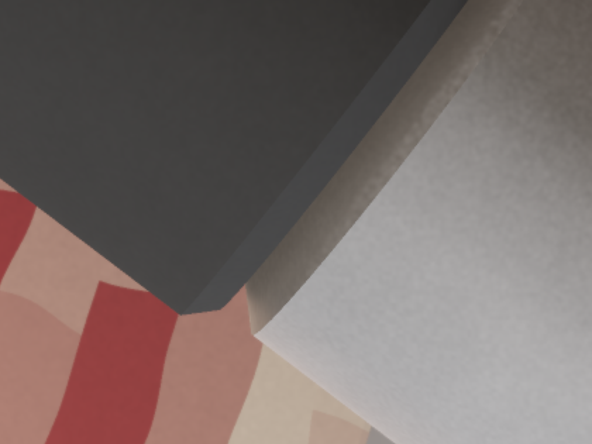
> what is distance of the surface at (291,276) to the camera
about 7.9 inches
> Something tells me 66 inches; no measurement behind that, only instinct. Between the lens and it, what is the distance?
about 7.9 inches
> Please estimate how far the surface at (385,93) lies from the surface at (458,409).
about 1.3 inches
